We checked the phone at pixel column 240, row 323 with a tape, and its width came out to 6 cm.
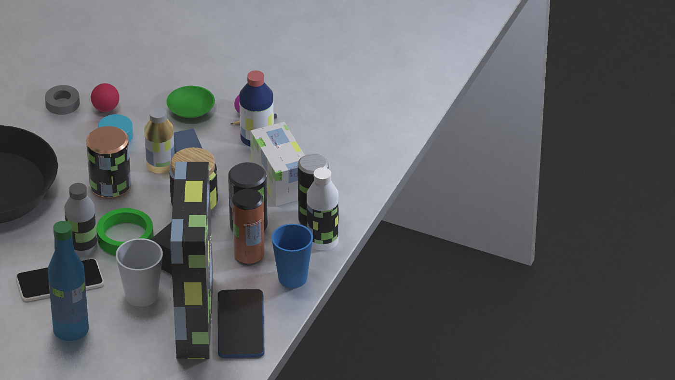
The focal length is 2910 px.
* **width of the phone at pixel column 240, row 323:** 6 cm
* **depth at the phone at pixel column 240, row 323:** 386 cm
